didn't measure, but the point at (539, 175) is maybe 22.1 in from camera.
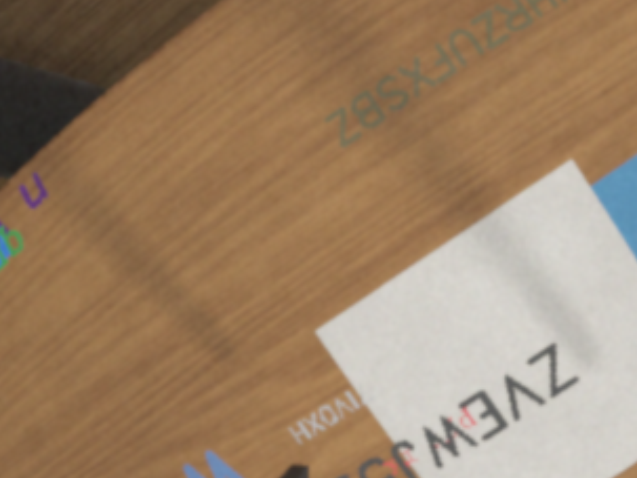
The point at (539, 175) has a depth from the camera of 6.3 in.
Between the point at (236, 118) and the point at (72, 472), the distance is 4.7 in.
